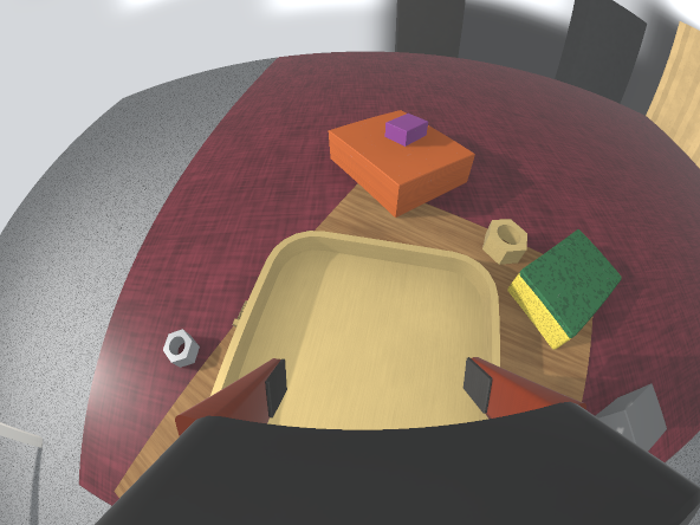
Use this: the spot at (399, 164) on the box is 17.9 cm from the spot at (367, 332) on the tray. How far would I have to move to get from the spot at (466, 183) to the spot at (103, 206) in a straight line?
I get 264.2 cm.
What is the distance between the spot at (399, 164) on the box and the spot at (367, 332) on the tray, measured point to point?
It comes to 17.9 cm.
